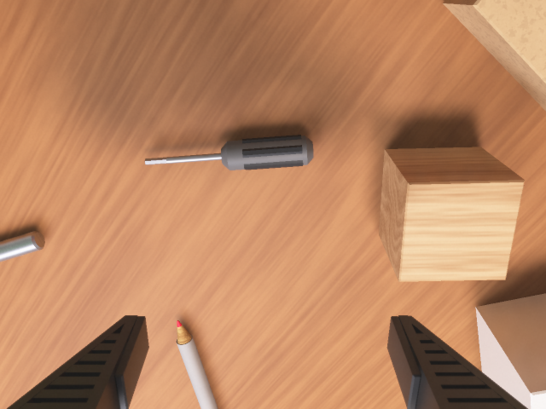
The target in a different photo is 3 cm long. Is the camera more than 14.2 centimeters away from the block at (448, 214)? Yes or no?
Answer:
Yes.
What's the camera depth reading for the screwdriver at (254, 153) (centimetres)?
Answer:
Roughly 21.4 centimeters from the viewpoint.
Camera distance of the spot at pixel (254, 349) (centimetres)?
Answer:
Roughly 27.5 centimeters.
